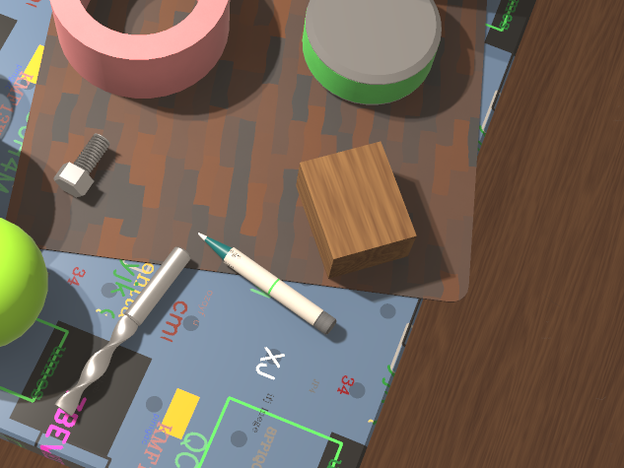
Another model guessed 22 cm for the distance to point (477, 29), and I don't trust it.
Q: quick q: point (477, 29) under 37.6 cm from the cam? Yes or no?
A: No
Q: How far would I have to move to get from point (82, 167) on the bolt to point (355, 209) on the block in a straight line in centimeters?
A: 16.4 cm
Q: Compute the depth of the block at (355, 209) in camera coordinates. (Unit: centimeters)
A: 68.9 cm
